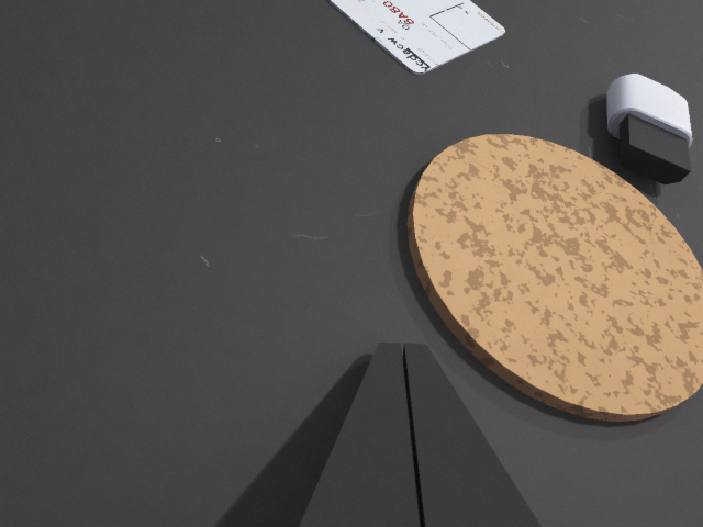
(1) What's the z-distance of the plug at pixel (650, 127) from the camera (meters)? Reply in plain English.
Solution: Relative to the camera, the plug at pixel (650, 127) sits at a depth of 0.207 m.
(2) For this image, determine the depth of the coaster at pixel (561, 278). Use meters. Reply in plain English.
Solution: Relative to the camera, the coaster at pixel (561, 278) sits at a depth of 0.164 m.
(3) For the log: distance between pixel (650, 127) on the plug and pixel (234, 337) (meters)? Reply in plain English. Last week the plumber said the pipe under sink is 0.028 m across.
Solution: A straight line from pixel (650, 127) on the plug to pixel (234, 337) would be 0.15 m long.
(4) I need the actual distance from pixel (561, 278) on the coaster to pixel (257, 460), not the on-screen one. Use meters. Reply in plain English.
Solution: Between pixel (561, 278) on the coaster and pixel (257, 460), the distance is 0.089 m.
